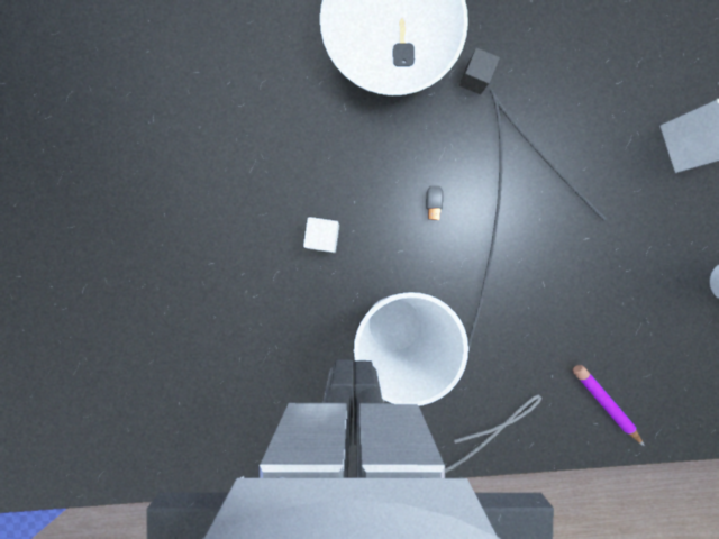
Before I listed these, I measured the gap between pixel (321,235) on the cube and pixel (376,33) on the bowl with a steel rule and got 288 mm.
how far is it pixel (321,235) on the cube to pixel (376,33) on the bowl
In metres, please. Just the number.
0.288
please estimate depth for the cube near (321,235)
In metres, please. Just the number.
0.396
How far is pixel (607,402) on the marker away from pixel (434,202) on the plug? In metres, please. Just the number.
0.362
